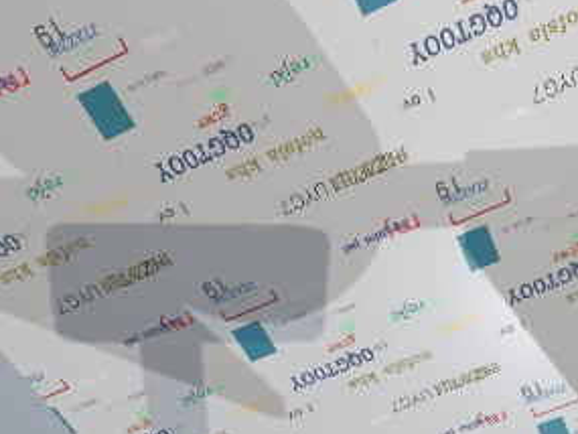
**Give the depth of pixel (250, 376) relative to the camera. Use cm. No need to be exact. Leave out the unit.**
18

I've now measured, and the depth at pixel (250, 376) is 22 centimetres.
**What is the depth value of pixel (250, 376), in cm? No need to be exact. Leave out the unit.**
22

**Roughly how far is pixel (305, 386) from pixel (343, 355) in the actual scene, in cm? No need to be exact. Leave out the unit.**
2

